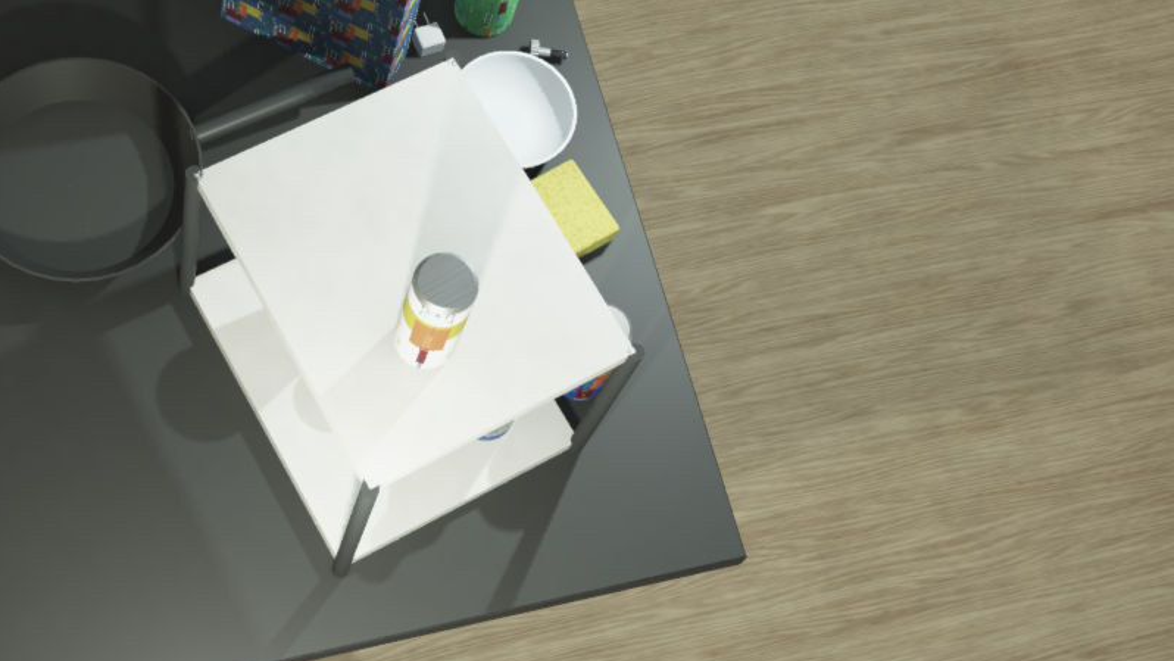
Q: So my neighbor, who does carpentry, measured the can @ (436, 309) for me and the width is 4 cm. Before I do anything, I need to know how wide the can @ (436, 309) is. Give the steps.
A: True size = 4.0 cm, as given
Answer: 4.0 cm
